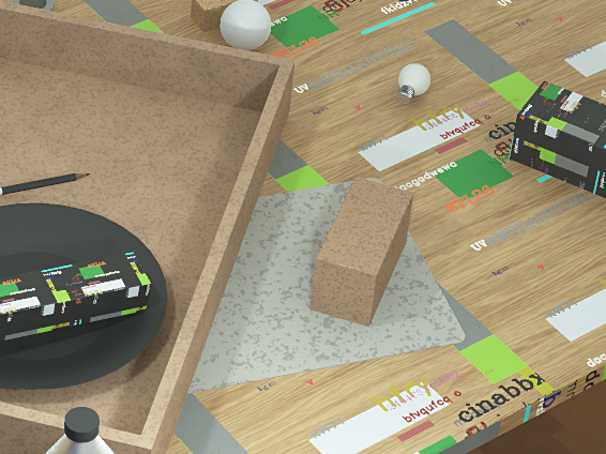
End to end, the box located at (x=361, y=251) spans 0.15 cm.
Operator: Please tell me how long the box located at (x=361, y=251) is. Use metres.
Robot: About 0.15 meters, going by the photo. Is 0.15 cm a typo?
